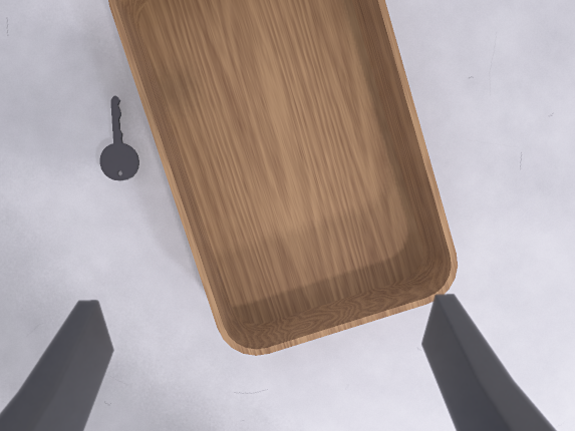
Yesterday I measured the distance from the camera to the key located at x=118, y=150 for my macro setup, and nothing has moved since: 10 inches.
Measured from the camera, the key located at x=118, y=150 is 10 inches away.
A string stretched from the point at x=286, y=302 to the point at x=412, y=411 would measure 4 inches.
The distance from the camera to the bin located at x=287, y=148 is 10 inches.
